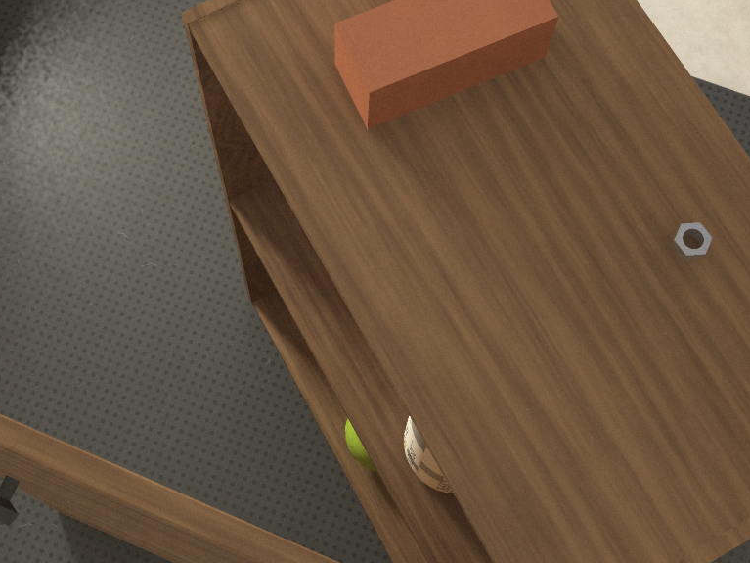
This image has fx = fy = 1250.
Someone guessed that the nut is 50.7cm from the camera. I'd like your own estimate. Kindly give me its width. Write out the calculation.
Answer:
Depth ≈ 59.9 cm
Opposite edges: (677, 228), (704, 255)
Apparent span = √((704 − 677)² + (255 − 228)²) = 38 px
Actual span = depth × apparent span / focal length = 59.9 × 38 / 1250 = 1.8 cm
